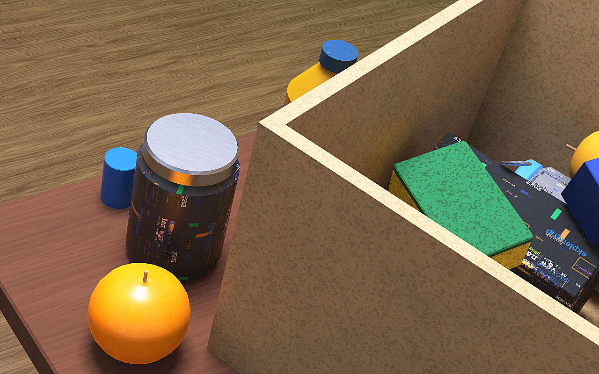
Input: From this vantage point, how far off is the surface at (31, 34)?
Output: Looks like 232.2 centimeters.
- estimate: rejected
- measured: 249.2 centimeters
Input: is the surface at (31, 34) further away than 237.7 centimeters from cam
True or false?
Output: True
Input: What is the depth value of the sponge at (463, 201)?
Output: Depth: 82.3 centimeters.
